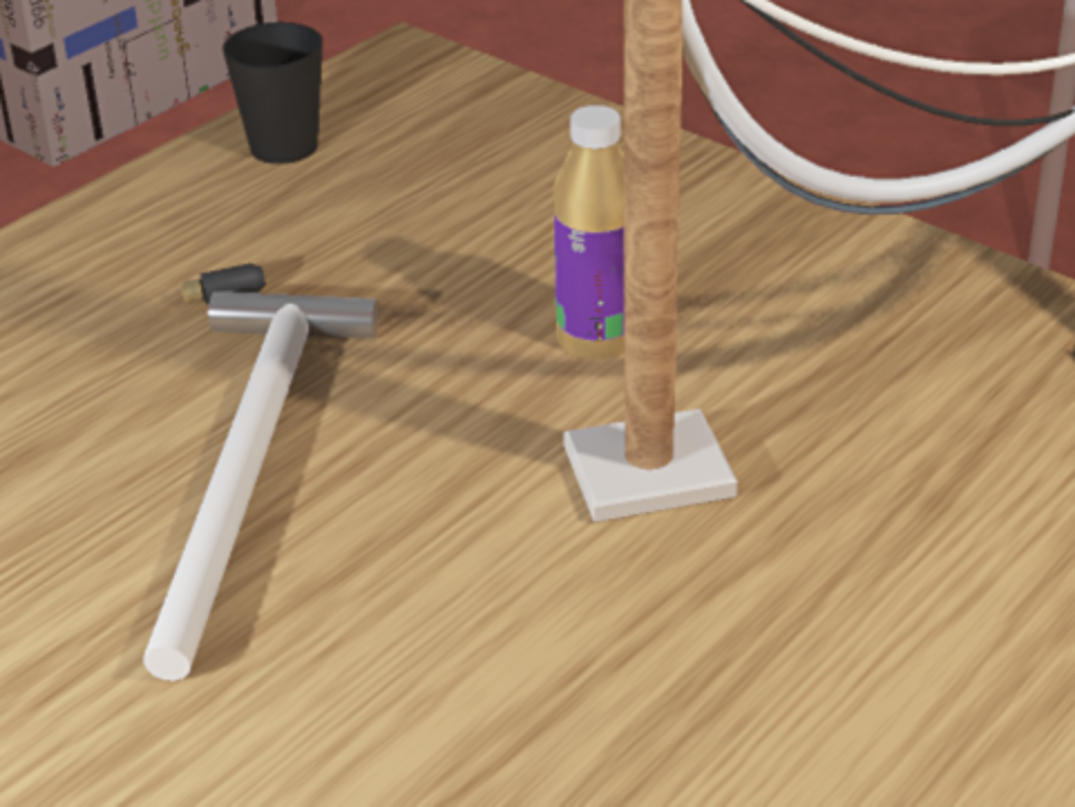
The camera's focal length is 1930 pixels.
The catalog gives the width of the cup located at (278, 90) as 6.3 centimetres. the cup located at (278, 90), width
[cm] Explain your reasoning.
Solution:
Real size ≈ 6.3 cm (your figure)
So the width is 6.3 cm.
